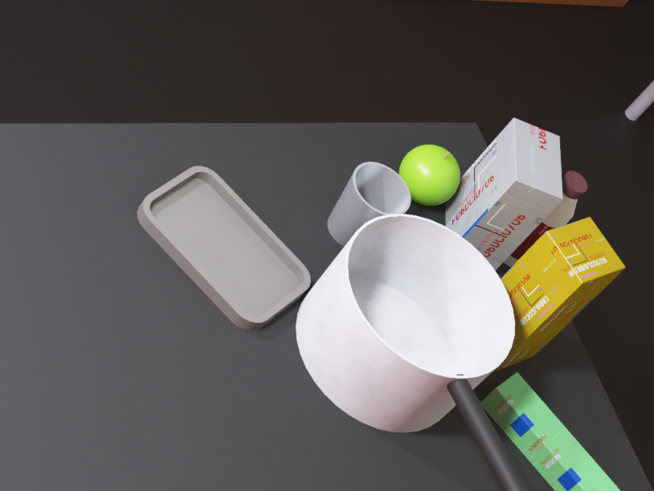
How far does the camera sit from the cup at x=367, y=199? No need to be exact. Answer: 2.2 meters.
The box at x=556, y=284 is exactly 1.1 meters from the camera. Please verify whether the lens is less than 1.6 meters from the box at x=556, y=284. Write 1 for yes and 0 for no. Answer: 1
